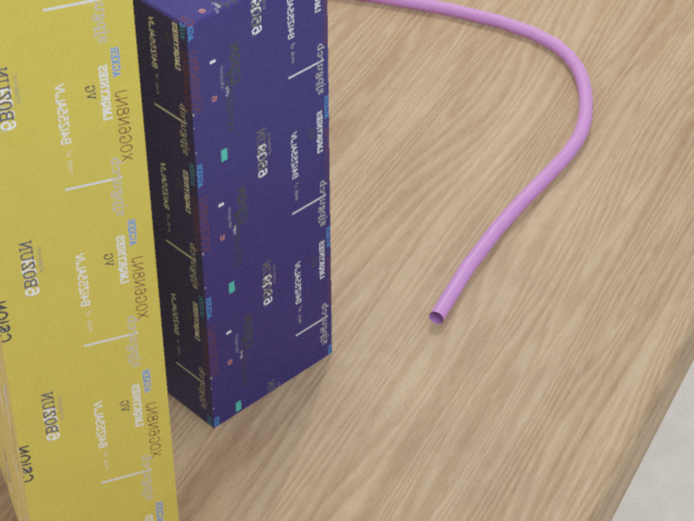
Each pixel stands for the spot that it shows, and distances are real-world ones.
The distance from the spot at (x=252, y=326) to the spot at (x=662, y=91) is 307 mm.
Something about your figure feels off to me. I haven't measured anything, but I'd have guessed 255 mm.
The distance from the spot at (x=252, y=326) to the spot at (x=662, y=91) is 307 mm.
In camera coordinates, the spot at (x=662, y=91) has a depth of 970 mm.
